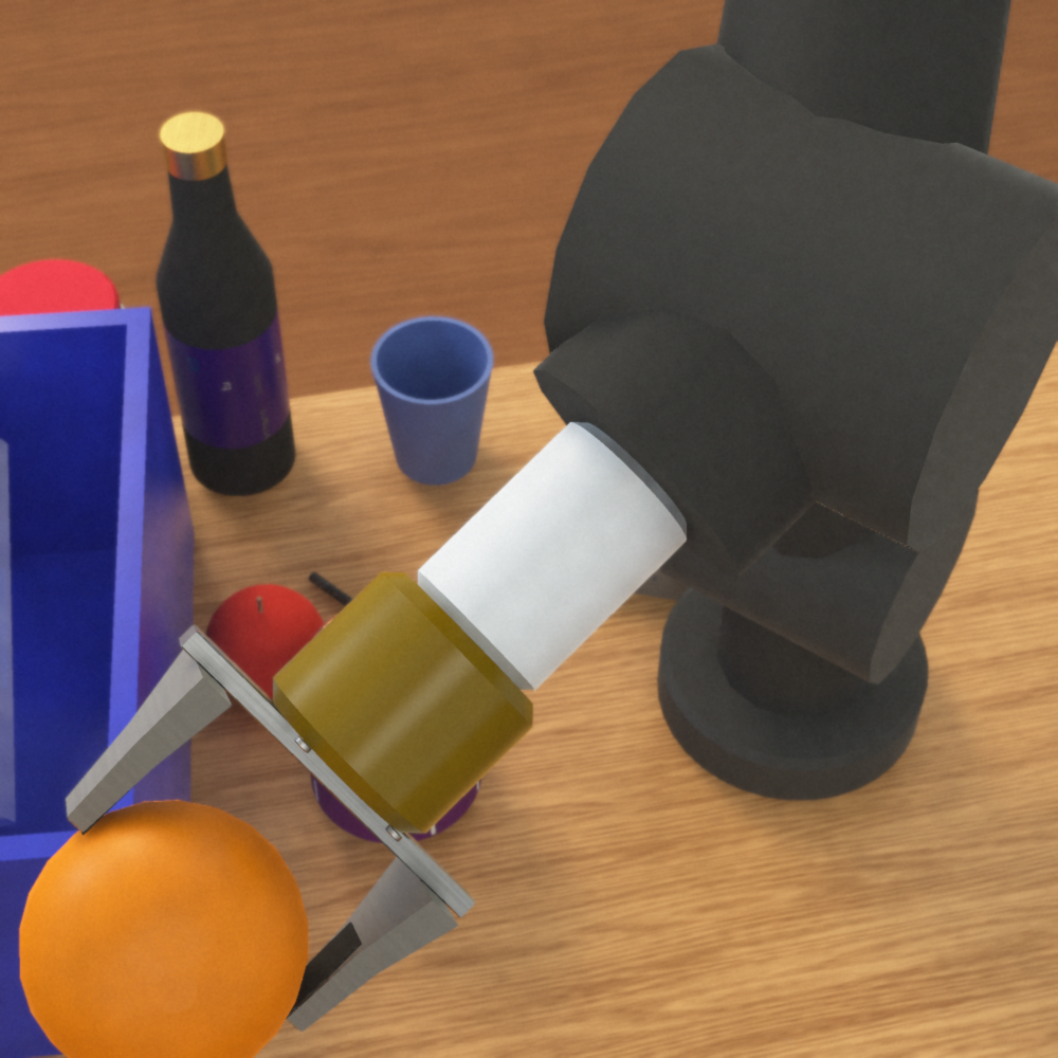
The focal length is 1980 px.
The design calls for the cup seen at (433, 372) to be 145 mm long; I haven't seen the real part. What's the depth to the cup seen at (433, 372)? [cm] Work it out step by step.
Physical span ≈ 9.1 cm
Opposite edges: (421, 318), (461, 477)
Span in the image = √((461 − 421)² + (477 − 318)²) = 164 px
Distance = focal length × physical span / span in the image = 1980 × 9.1 / 164 = 109.9 cm
